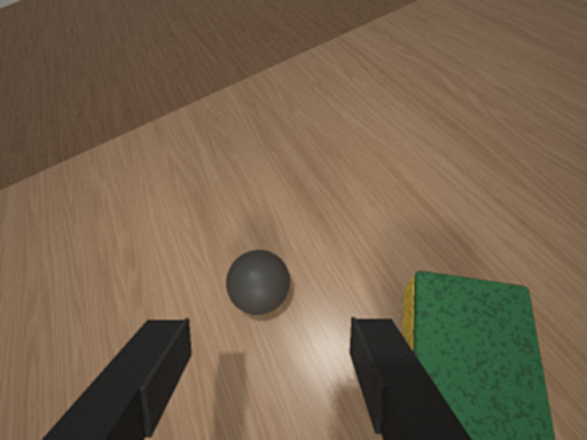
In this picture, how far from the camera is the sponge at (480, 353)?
approximately 13.5 cm
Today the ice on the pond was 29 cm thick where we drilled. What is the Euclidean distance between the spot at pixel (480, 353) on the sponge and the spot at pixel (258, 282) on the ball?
approximately 12 cm
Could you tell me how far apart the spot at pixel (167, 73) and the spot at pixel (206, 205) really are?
approximately 196.3 cm
